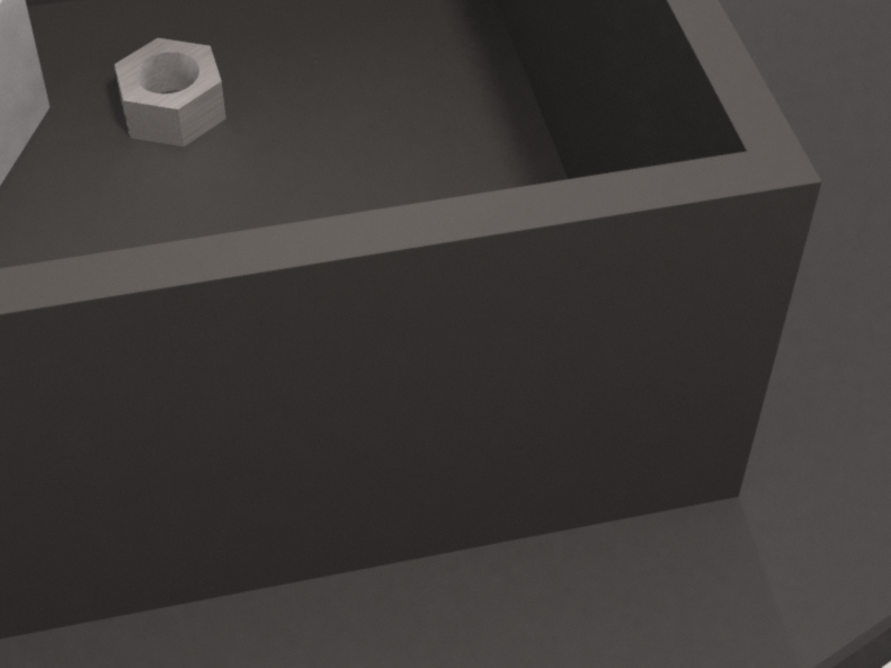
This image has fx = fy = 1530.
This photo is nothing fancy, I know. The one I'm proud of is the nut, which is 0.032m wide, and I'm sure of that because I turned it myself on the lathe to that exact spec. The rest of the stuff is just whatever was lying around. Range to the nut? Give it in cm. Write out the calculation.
True size ≈ 3.2 cm (as stated)
Edge pixels: (121, 102), (221, 82)
Apparent size = √((221 − 121)² + (102 − 82)²) = 102 px
Depth = focal length × true size / apparent size = 1530 × 3.2 / 102 = 48.0 cm
